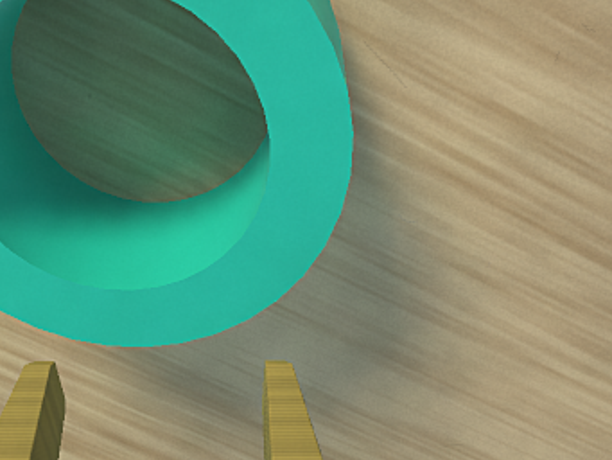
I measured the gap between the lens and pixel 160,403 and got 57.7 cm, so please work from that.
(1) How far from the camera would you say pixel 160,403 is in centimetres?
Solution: 57.7 cm
